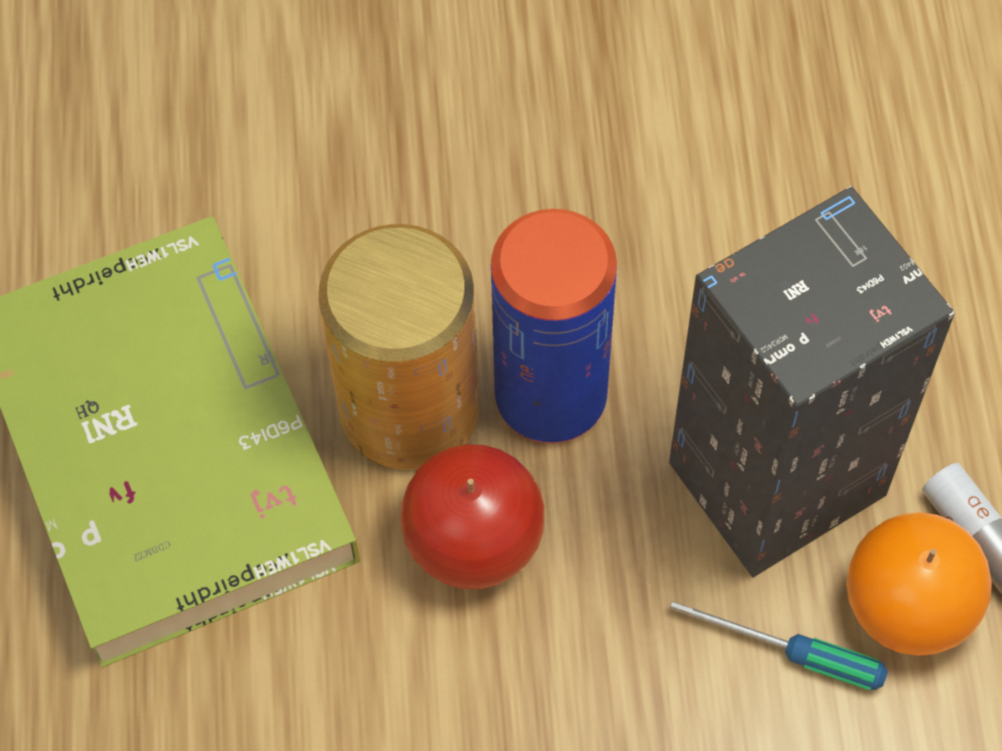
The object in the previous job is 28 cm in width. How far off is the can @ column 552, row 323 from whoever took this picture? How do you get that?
Physical span ~ 5.1 cm
Edges: (493, 325), (612, 325)
Span in the image = 612 - 493 = 119 px
Focal length ~ 2230 px
Depth = focal length * physical span / span in the image = 2230 * 5.1 / 119 = 95.6 cm
